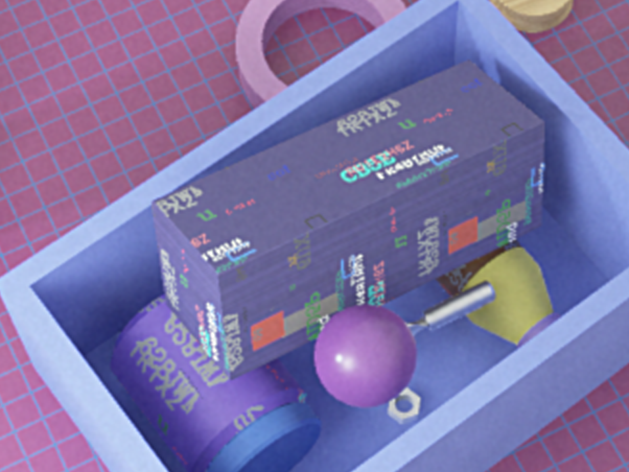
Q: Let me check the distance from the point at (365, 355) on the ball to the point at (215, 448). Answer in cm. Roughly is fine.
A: 10cm.
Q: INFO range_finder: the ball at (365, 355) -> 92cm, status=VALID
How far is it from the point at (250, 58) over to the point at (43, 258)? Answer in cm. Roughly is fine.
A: 22cm.
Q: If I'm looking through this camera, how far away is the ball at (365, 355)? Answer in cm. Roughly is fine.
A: 92cm.
